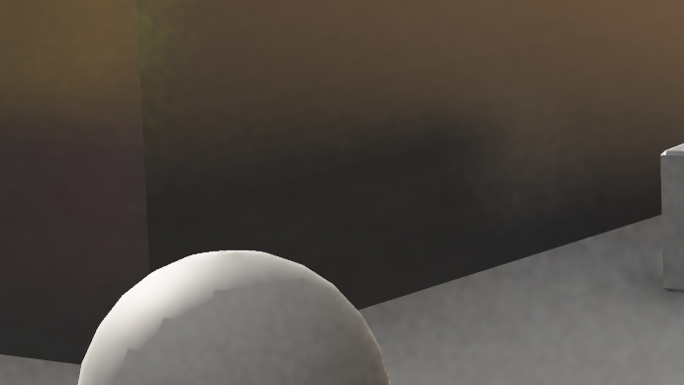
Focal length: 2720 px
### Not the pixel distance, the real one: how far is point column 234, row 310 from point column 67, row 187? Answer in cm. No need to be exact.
approximately 15 centimetres

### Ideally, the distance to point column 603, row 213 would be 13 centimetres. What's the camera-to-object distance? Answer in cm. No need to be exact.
approximately 62 centimetres

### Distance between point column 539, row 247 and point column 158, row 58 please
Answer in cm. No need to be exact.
approximately 14 centimetres

